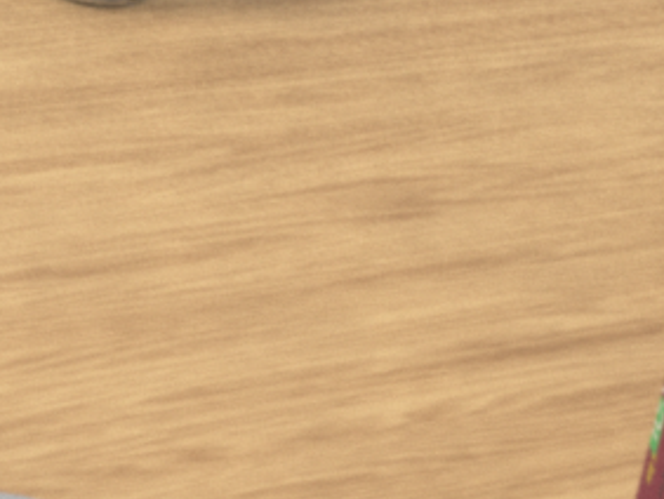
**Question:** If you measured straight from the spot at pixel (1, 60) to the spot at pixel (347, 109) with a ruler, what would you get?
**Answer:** 143mm

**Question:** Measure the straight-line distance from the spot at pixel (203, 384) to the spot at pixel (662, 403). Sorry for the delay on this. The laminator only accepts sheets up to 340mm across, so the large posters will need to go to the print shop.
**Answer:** 170mm

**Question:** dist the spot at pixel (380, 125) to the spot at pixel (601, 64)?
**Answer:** 135mm

